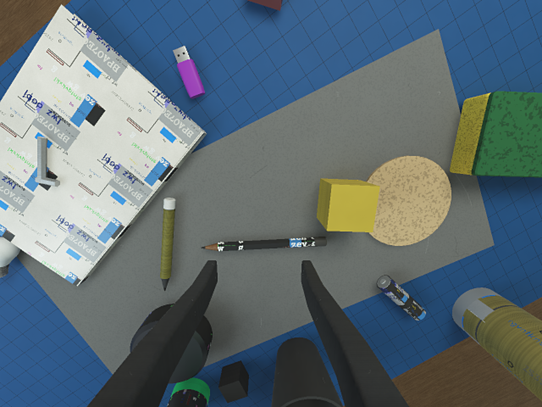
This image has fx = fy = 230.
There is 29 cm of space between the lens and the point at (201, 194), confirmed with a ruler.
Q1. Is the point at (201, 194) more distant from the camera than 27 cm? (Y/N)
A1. Y

